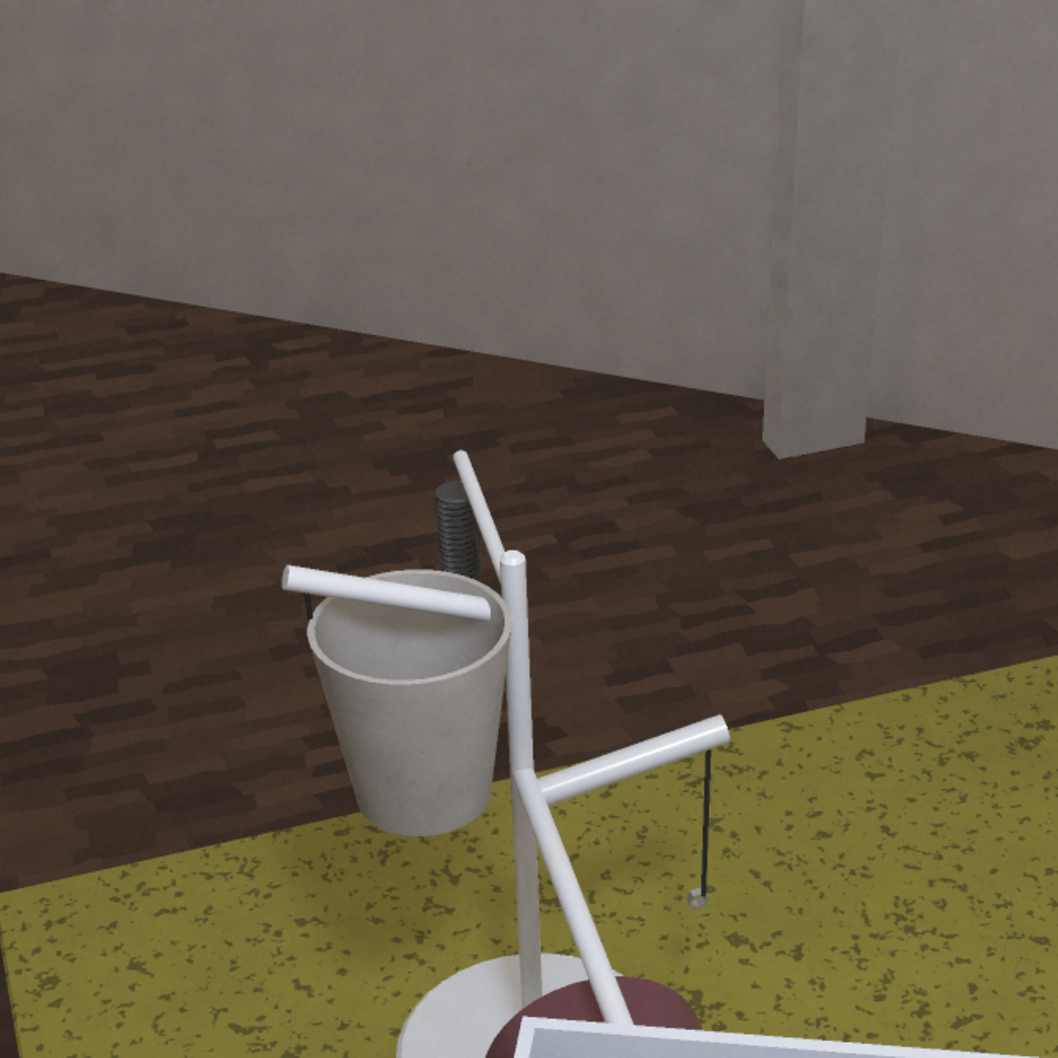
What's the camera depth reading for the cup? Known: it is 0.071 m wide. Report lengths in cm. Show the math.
Actual size ≈ 7.1 cm, as given
Edges: (324, 690), (500, 713)
Apparent size = √((500 - 324)² + (713 - 690)²) = 177 px
Focal length ≈ 1940 px
Distance from the camera = focal length · actual size / apparent size = 1940 · 7.1 / 177 = 77.8 cm
